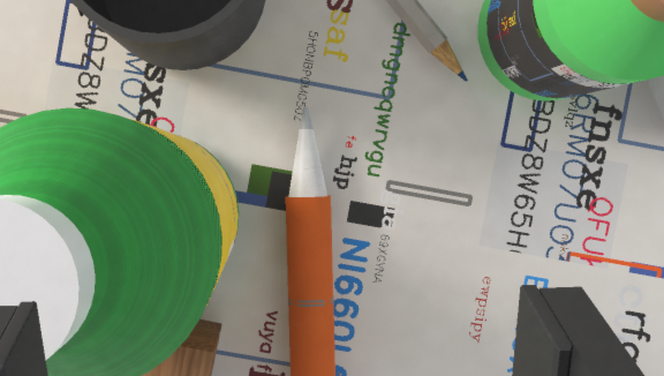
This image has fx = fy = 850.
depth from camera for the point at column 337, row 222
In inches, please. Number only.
13.7
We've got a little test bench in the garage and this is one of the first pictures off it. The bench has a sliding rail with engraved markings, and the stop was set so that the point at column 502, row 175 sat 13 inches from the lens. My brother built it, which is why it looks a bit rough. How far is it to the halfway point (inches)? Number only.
6.5
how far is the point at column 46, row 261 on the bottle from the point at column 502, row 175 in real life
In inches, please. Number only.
9
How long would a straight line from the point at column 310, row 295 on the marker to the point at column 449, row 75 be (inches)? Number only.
3.9
